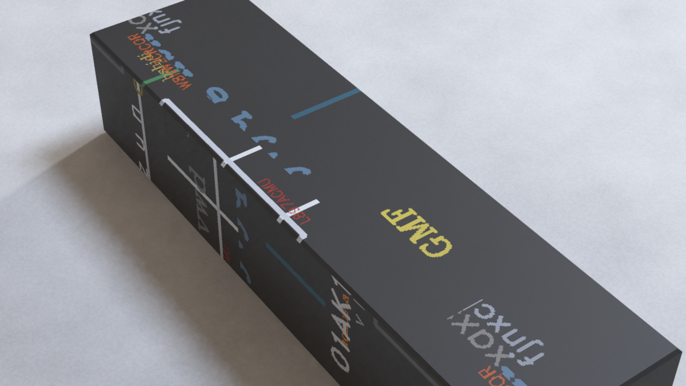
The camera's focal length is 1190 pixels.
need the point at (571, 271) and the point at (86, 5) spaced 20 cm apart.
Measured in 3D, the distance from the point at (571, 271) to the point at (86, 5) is 21 cm.
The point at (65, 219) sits 32 cm from the camera.
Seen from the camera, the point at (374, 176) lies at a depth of 28 cm.
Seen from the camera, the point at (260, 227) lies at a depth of 28 cm.
